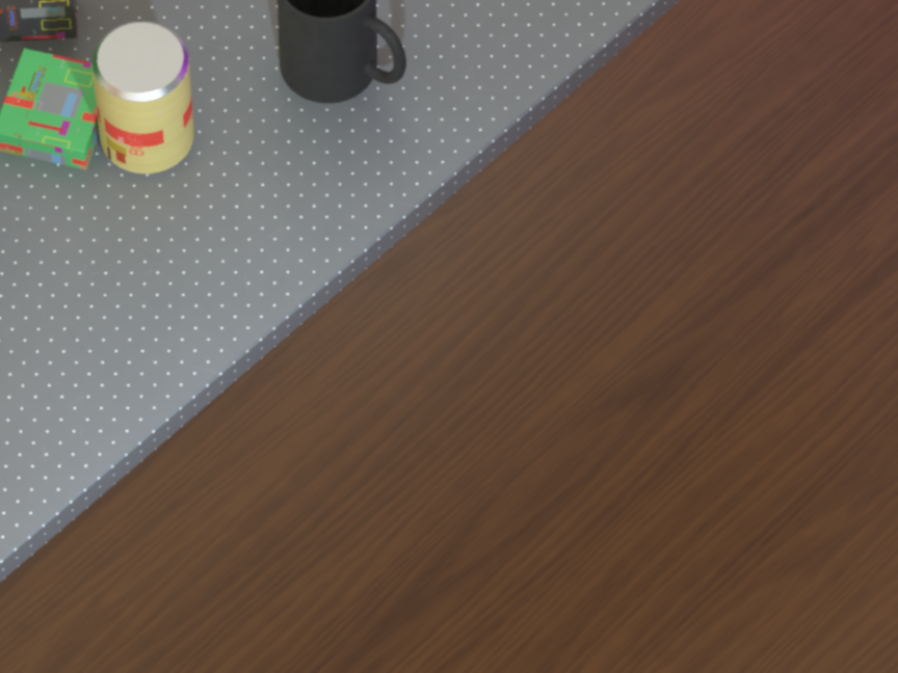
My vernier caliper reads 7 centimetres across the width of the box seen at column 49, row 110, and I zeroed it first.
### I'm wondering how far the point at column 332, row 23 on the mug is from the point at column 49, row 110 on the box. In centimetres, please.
22 centimetres.

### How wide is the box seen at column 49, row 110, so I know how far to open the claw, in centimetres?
7 centimetres.

